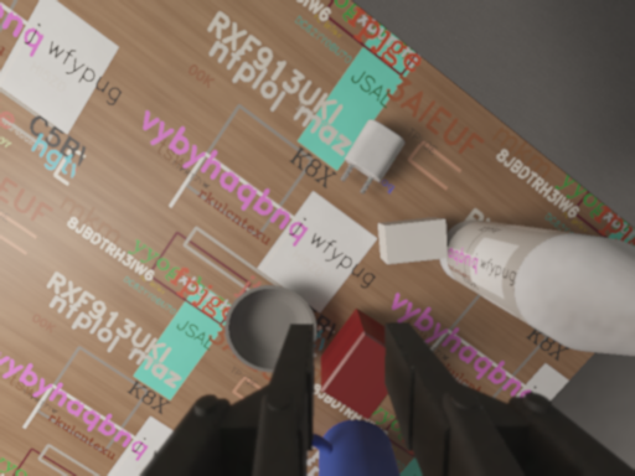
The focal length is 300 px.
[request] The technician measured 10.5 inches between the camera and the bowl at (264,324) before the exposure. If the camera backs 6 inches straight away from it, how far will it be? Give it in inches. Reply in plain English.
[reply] That comes to 16.5 inches.
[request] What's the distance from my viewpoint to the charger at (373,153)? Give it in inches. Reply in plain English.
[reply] 9.1 inches.
